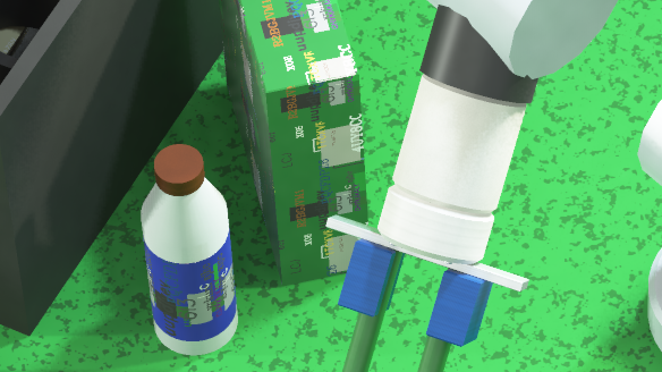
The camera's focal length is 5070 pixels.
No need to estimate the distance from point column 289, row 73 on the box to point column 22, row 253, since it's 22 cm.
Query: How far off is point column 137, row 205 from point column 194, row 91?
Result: 10 cm
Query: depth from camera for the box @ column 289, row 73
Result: 317 cm
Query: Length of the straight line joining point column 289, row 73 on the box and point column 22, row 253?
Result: 22 cm
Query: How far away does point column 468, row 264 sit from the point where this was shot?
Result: 302 cm
